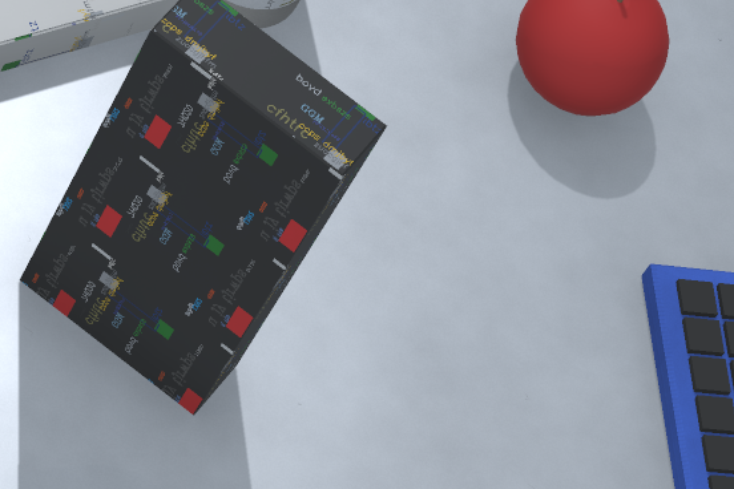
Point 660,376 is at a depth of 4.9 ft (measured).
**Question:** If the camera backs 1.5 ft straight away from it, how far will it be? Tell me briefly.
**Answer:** Going by the figure you gave, it's 6.4 ft.

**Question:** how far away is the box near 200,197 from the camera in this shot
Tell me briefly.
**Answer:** Along the camera's viewing axis, the box near 200,197 is 4.4 ft out.

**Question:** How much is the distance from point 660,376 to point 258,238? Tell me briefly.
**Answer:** Going straight from point 660,376 to point 258,238 covers 0.7 ft.

